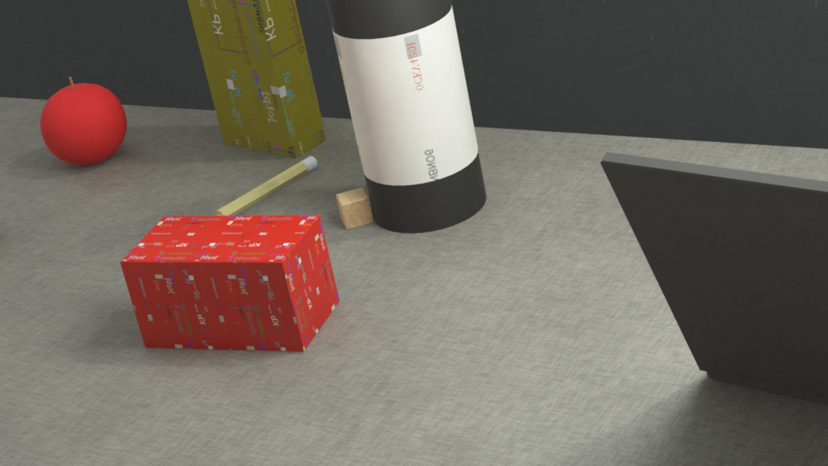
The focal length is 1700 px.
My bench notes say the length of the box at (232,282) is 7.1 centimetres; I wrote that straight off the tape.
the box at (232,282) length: 7.1 centimetres.
